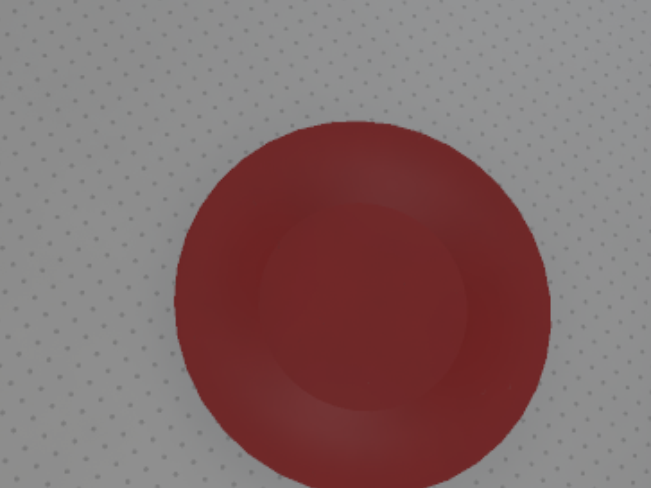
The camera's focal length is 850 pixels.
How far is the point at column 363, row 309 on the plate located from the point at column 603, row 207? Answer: 163 millimeters
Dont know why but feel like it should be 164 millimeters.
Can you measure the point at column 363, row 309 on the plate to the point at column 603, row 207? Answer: 163 millimeters
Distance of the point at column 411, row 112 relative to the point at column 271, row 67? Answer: 86 millimeters
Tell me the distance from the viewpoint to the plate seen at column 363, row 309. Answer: 458 millimeters
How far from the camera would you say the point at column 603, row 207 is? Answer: 501 millimeters
